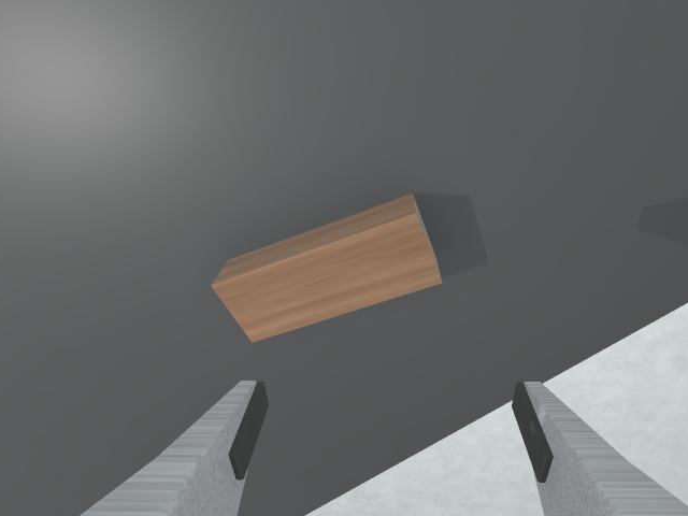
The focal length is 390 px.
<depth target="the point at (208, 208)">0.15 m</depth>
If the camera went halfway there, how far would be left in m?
0.075

